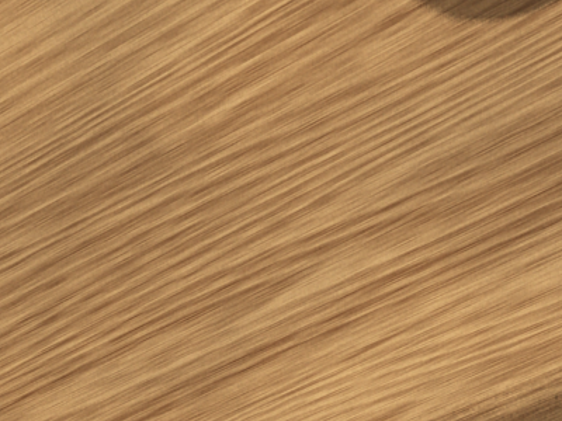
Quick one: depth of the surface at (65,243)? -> About 20.3 centimeters
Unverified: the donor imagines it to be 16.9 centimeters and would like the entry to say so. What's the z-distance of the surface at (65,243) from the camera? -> About 20.3 centimeters
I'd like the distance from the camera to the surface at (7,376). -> About 21.4 centimeters
